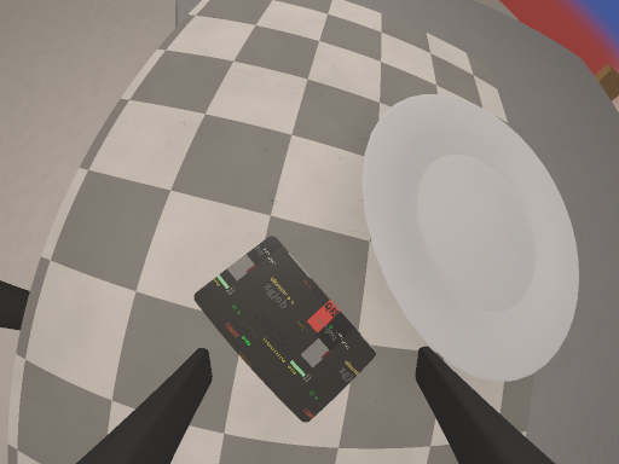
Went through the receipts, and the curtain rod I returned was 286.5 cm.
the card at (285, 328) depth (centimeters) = 14.7
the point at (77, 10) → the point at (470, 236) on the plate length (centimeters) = 253.8
